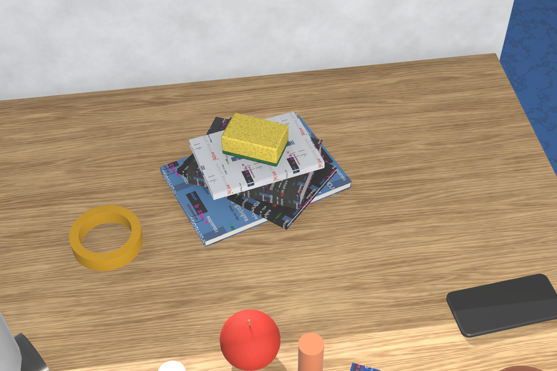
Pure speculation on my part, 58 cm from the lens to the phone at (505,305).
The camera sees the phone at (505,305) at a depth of 111 cm.
